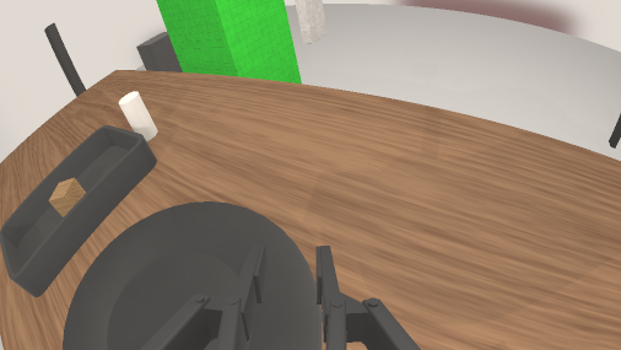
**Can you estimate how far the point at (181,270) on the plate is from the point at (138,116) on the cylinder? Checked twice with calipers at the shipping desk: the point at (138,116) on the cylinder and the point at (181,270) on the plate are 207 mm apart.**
207 mm

